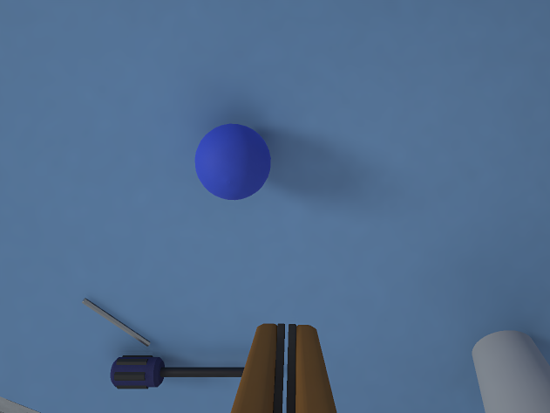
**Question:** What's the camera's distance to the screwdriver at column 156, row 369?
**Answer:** About 38.2 cm

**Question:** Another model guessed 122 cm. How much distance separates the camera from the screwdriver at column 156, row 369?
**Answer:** About 38.2 cm

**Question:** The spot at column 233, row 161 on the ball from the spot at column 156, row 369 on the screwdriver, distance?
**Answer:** About 22.4 cm

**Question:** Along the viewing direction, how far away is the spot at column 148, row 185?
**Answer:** About 30 cm

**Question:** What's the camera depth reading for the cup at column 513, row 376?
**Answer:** About 32.6 cm

